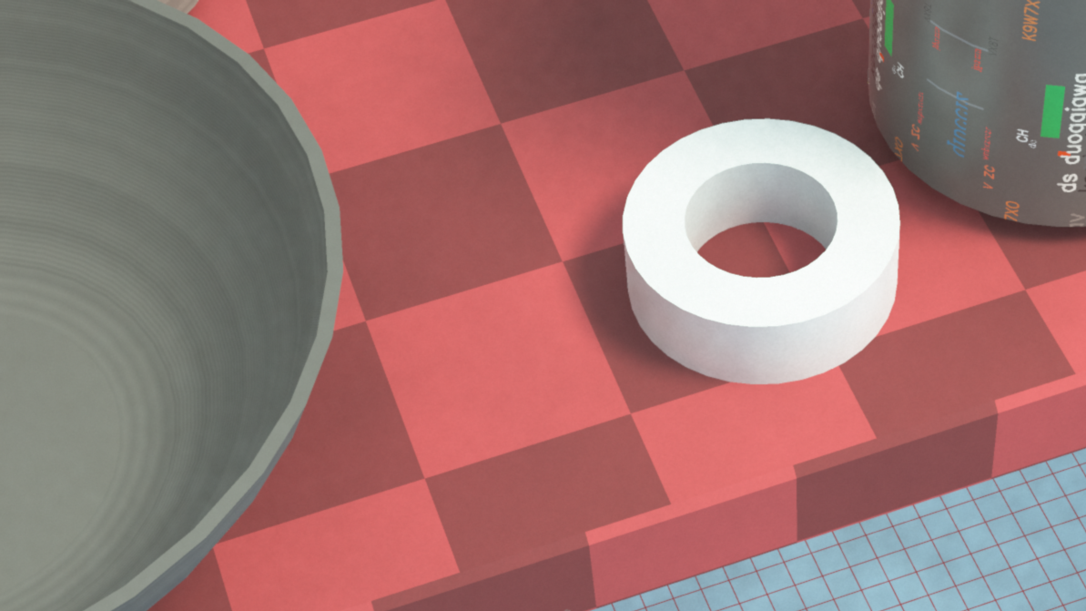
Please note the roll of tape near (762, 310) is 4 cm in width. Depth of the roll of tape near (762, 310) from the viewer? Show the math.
Actual size ≈ 4.0 cm (as stated)
Edge pixels: (624, 251), (898, 251)
Apparent size = 898 - 624 = 274 px
Focal length ≈ 2510 px
Distance = focal length × actual size / apparent size = 2510 × 4.0 / 274 = 36.6 cm
